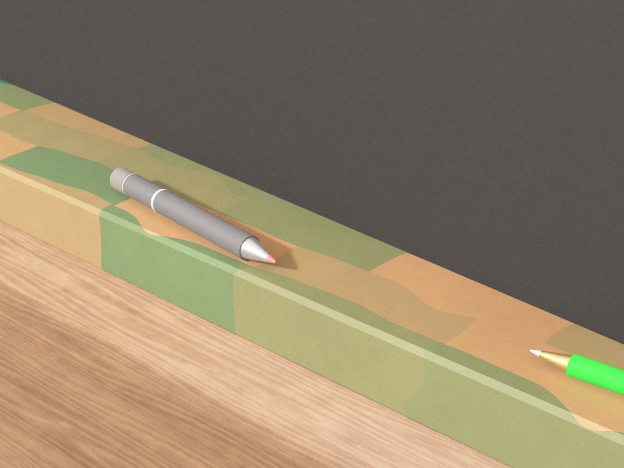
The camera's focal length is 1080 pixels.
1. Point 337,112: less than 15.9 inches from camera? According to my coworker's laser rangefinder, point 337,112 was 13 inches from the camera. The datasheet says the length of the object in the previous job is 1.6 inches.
yes
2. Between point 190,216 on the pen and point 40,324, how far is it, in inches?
48.9 inches
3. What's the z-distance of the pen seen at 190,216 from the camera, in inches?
13 inches
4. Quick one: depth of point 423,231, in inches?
12.6 inches
